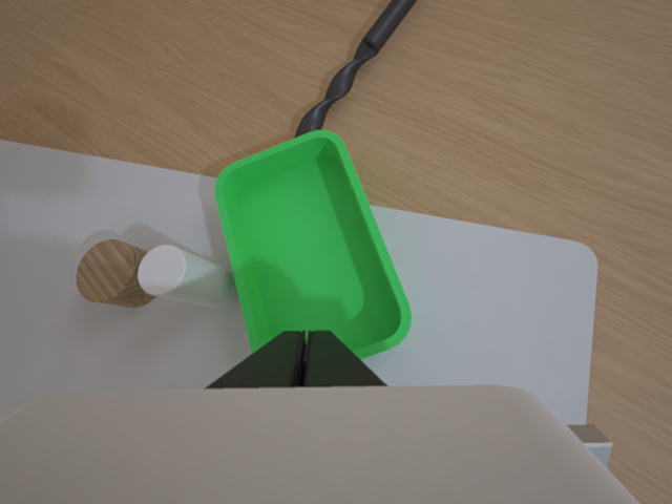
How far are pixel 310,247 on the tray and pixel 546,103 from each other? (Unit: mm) 146 millimeters
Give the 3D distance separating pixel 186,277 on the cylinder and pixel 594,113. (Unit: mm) 210 millimeters
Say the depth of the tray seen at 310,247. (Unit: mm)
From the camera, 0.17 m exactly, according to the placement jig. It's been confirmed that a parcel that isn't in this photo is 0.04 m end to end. 170 millimeters
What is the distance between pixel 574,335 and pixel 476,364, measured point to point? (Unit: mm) 44 millimeters
